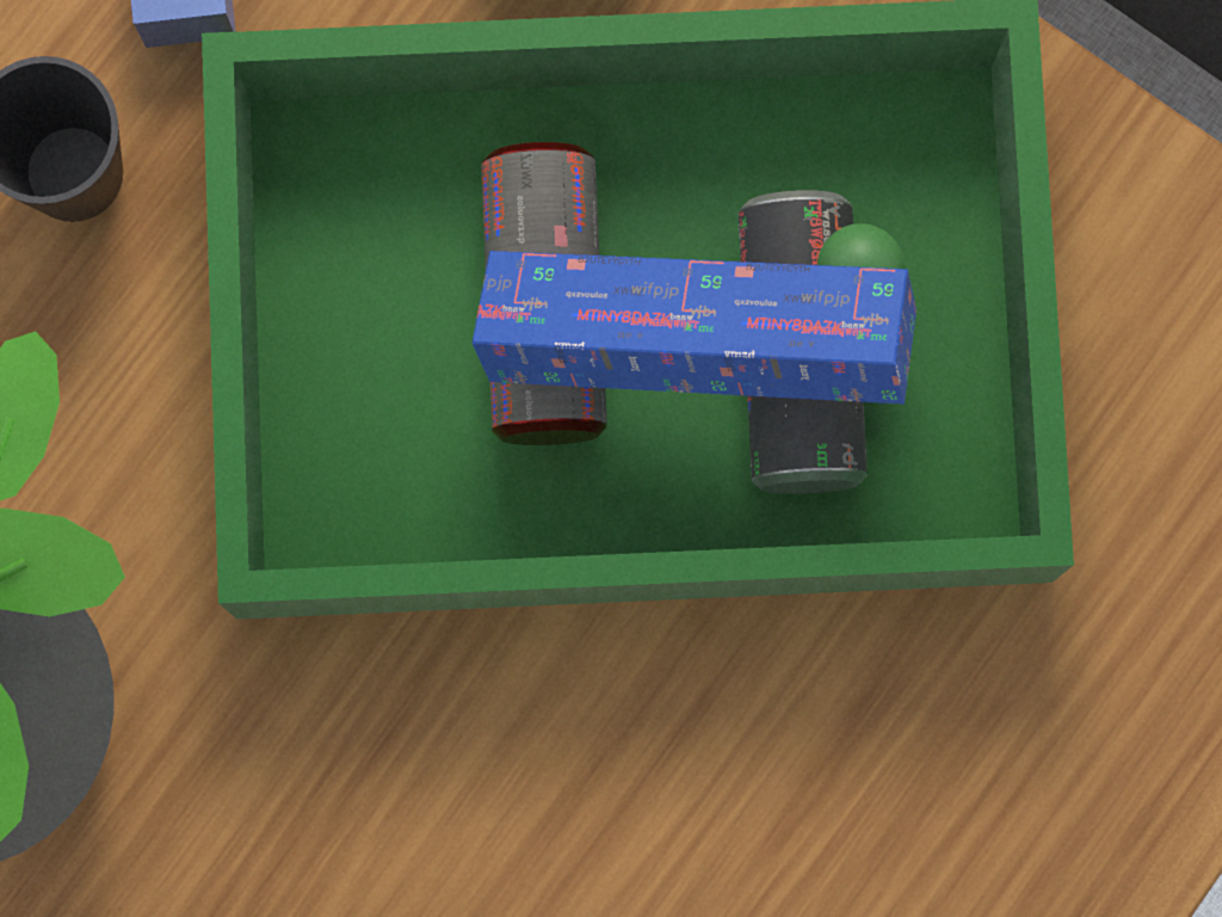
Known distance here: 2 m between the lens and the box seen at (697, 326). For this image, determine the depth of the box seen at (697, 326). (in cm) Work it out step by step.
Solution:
Distance ~ 200.0 cm (from the question)
Answer: 200.0 cm
